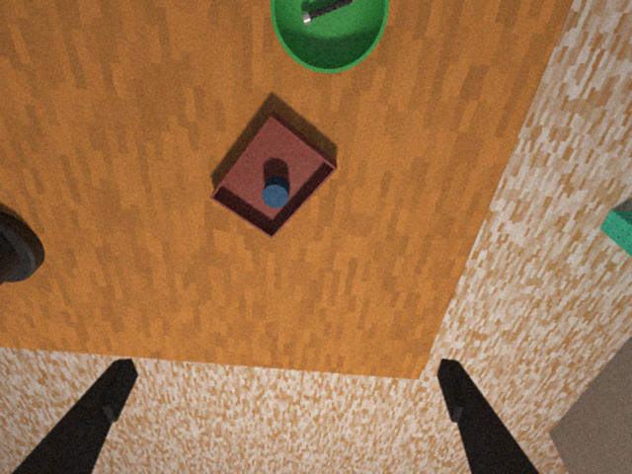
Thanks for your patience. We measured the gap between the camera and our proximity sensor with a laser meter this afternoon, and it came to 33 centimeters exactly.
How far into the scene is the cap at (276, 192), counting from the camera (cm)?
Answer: 35.3
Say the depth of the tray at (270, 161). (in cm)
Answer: 35.8
